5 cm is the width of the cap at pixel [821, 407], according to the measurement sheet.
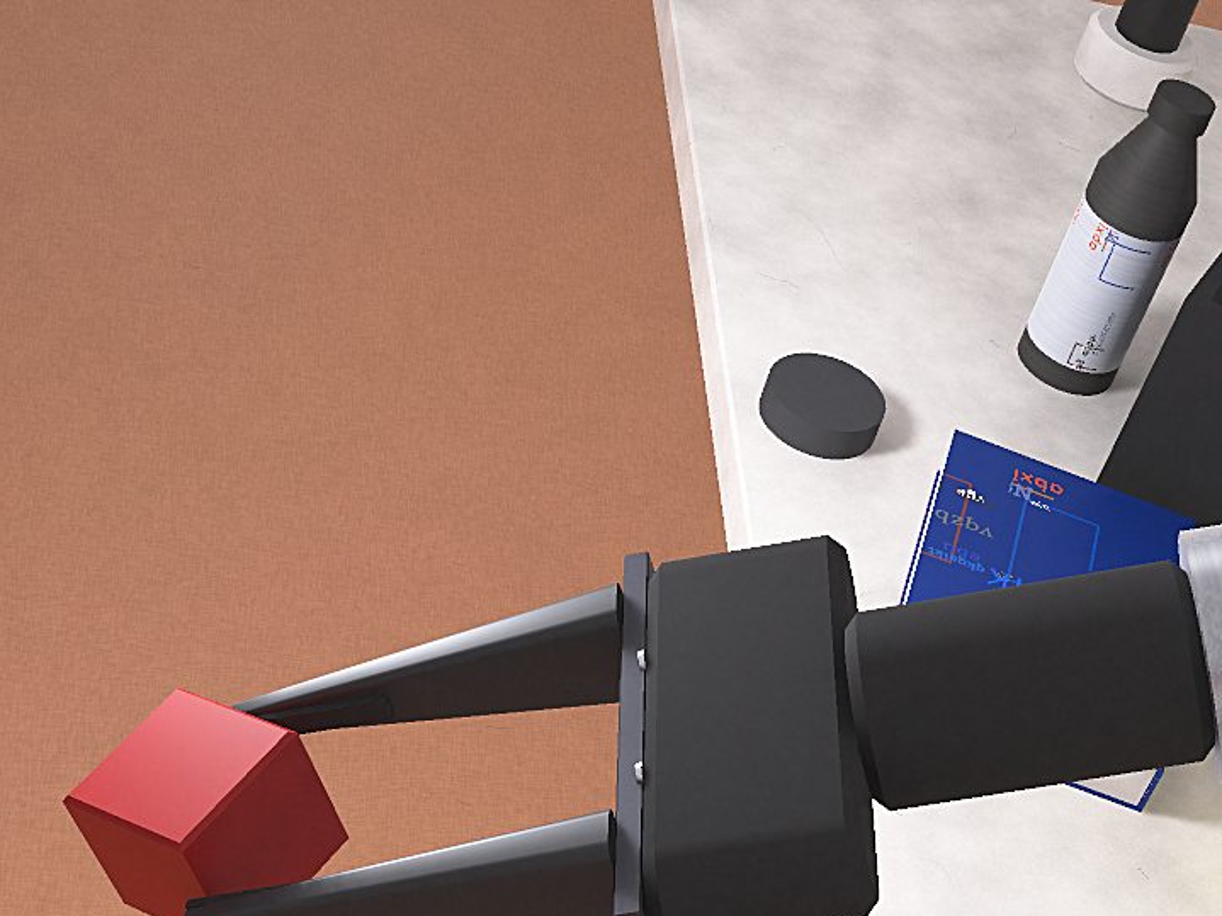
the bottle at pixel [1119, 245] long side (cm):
15
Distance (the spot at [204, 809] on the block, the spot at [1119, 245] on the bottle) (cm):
66
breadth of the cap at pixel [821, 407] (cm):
5
